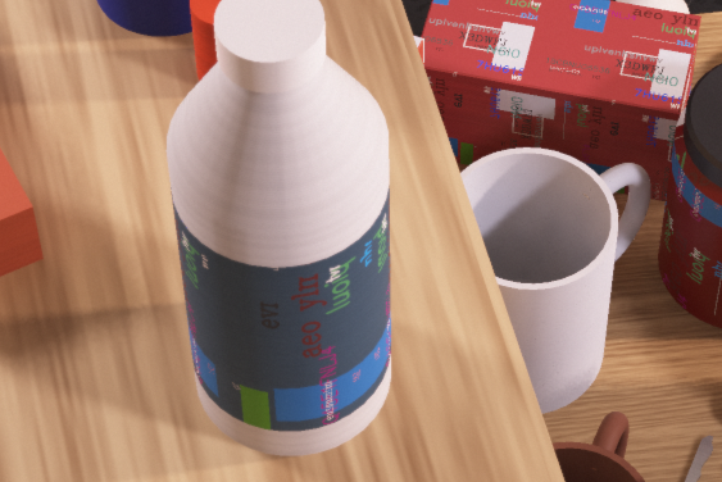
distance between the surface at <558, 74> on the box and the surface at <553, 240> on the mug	0.078 metres.
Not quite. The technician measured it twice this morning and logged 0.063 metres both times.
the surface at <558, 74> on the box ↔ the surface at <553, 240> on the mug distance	0.063 metres.
